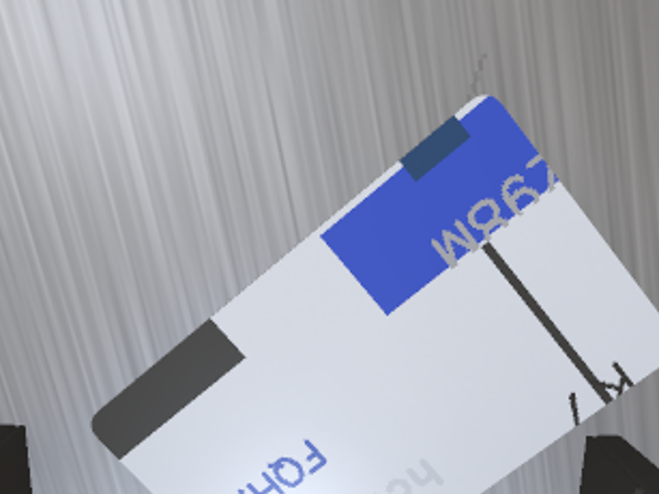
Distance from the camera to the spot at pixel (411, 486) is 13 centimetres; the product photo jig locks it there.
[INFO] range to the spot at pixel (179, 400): 12.5 centimetres
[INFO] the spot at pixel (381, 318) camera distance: 12.3 centimetres
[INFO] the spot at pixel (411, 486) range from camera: 13 centimetres
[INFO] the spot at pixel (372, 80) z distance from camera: 11.7 centimetres
